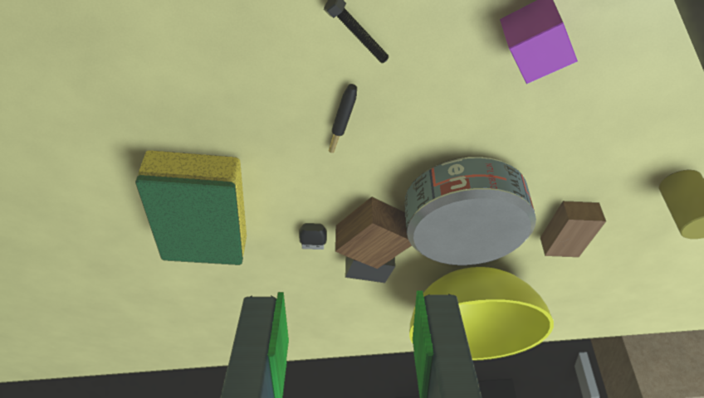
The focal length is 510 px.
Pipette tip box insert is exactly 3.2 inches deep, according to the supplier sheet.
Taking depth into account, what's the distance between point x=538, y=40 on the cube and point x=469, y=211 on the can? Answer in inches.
about 4.7 inches
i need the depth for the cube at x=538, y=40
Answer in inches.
about 9.3 inches
